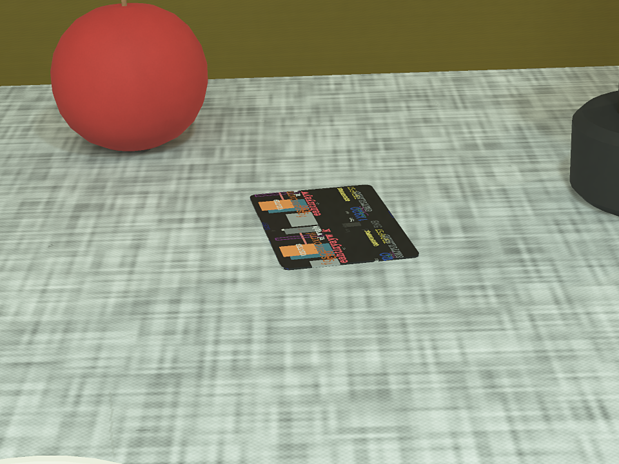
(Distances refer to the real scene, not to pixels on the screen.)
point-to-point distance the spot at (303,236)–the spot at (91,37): 154 millimetres
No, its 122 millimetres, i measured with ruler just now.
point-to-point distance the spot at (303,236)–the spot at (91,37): 122 millimetres
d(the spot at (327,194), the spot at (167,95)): 74 millimetres
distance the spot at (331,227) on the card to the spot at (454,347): 94 millimetres
